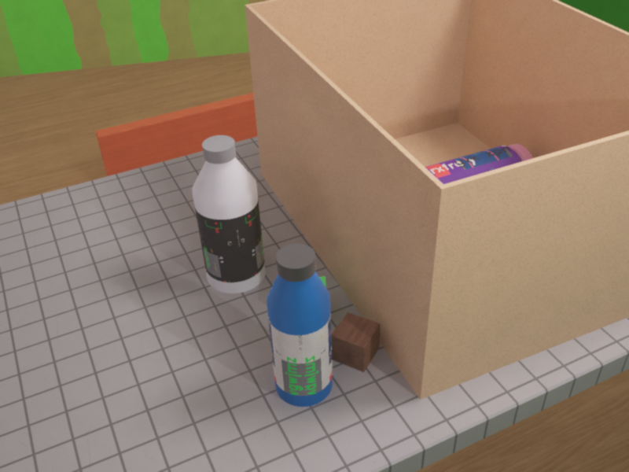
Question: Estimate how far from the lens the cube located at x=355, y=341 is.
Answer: ~0.596m.

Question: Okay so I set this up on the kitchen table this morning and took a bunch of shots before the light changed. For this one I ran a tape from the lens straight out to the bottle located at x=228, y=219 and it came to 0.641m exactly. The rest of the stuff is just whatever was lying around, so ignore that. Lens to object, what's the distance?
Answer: 0.641m.

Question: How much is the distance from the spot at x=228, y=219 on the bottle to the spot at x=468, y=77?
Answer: ~0.437m.

